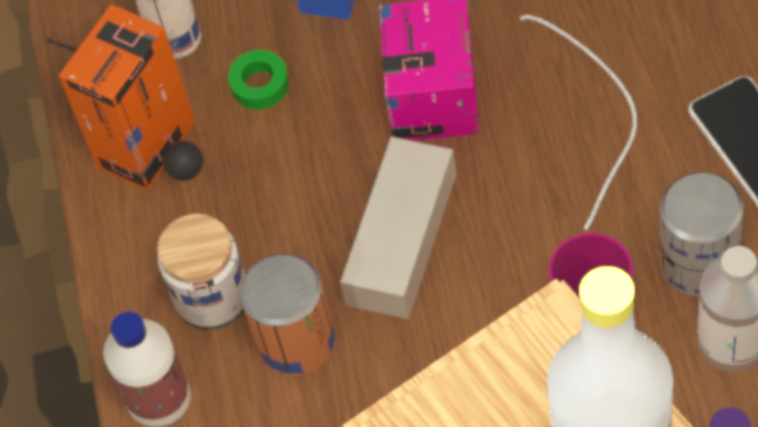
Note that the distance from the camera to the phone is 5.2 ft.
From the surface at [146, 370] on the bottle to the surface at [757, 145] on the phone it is 1.5 ft.
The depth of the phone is 5.2 ft.
